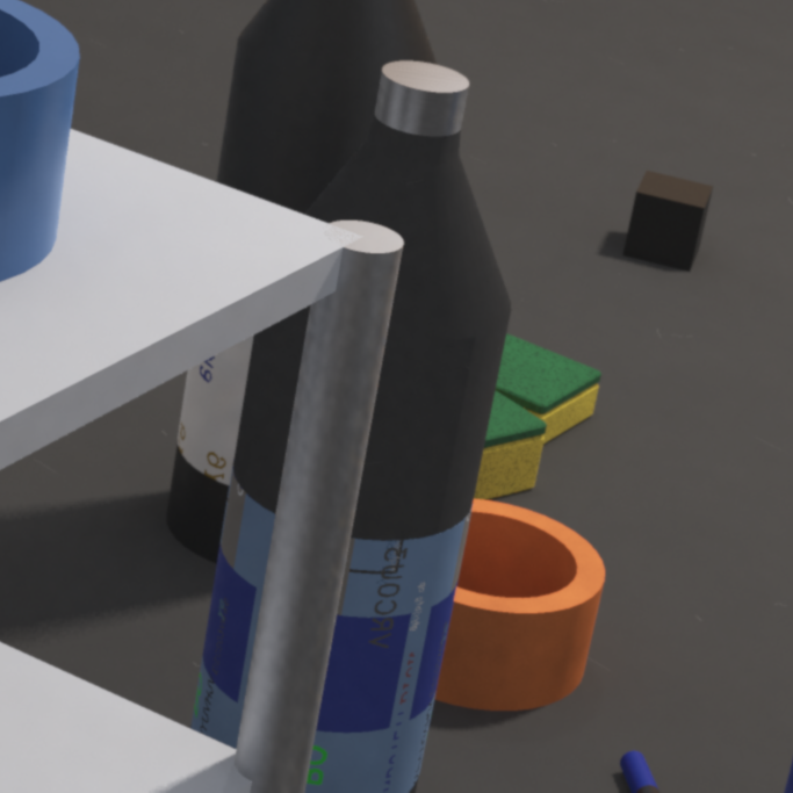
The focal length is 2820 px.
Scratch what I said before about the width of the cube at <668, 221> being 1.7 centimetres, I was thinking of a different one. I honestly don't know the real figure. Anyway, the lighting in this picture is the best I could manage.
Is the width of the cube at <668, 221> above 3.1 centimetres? Yes.
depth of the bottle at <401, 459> Roughly 96.9 centimetres.
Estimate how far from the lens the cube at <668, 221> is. Roughly 168.8 centimetres.
